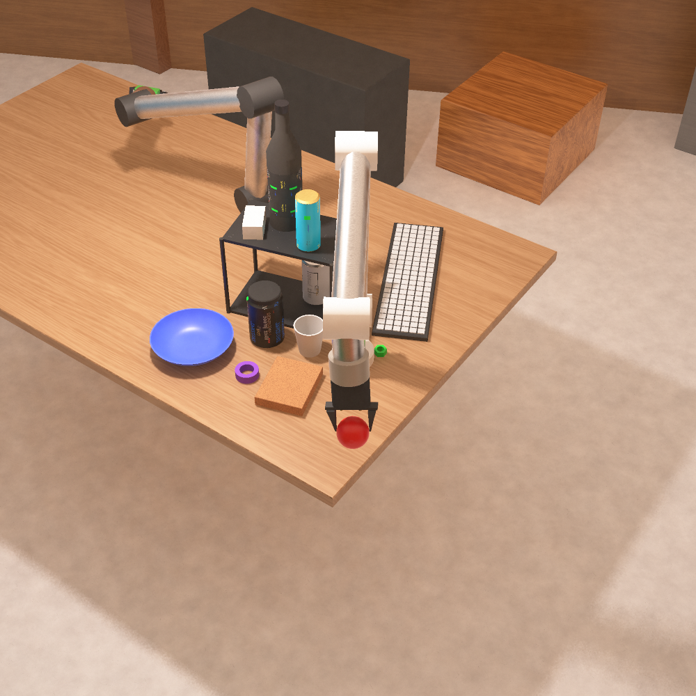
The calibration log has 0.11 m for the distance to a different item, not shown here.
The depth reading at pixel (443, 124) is 4.08 m.
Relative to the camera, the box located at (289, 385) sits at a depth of 2.16 m.
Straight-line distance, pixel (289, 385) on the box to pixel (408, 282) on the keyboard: 0.46 m.
